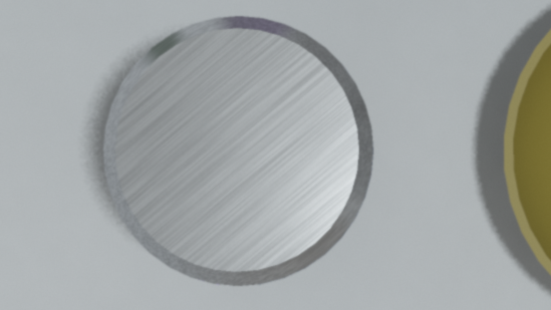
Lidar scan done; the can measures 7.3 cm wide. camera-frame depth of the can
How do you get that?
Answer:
Real span ≈ 7.3 cm (as stated)
Edge pixels: (143, 245), (333, 55)
Span in pixels = √((333 − 143)² + (245 − 55)²) = 269 px
Focal length ≈ 1350 px
Distance = focal length × real span ÷ span in pixels = 1350 × 7.3 ÷ 269 = 36.6 cm
